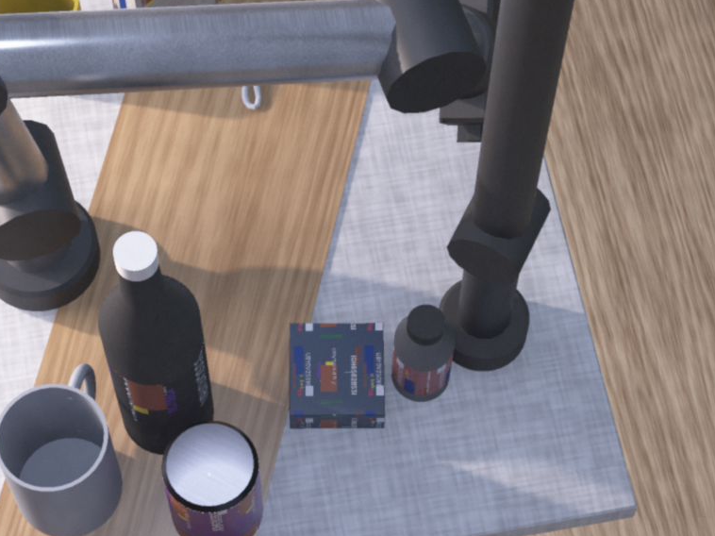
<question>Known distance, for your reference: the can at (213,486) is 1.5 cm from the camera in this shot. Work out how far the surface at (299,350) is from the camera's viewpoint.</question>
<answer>about 1.6 m</answer>
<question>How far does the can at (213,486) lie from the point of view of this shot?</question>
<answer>That 1.5 cm doesn't fit this picture. I'd estimate 1.47 m.</answer>
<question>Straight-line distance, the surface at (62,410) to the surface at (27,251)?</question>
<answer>about 0.13 m</answer>
